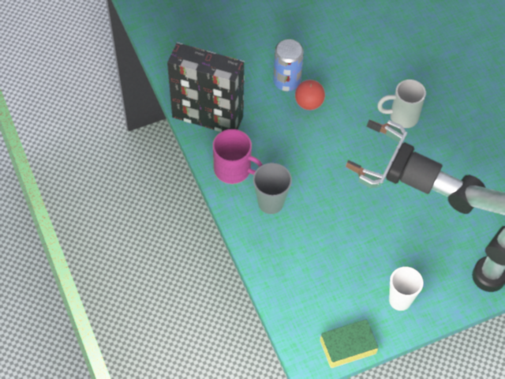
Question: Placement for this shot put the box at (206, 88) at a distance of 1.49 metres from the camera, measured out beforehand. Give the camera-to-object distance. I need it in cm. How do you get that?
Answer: Distance from the camera = 149.0 cm, as given
Answer: 149.0 cm
